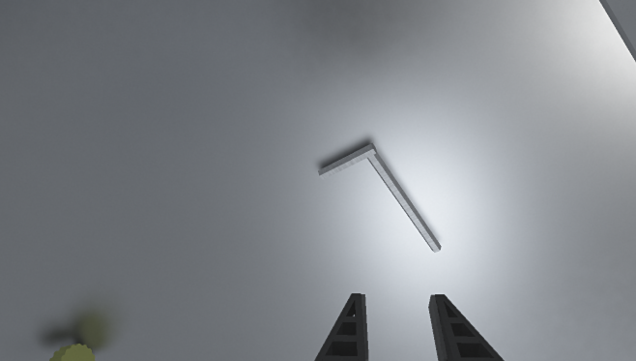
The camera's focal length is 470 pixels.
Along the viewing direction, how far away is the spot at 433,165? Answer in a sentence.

It's about 7.4 inches away.

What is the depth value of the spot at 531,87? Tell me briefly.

Looks like 6.6 inches.

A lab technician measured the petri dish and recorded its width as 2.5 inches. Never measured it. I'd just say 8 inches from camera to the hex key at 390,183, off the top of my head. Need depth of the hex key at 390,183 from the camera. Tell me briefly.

Looks like 7.5 inches.

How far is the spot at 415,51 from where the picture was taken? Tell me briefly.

6.3 inches from the camera.

